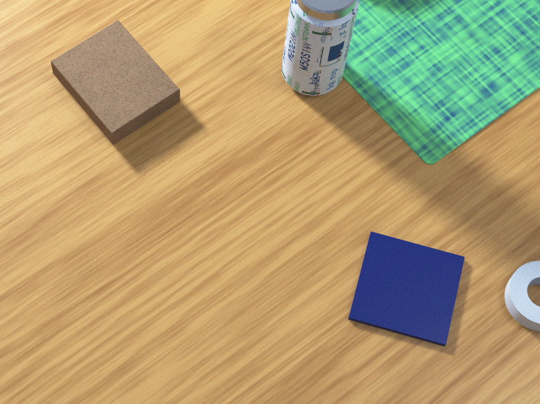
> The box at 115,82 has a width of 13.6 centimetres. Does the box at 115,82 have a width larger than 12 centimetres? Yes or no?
Yes.
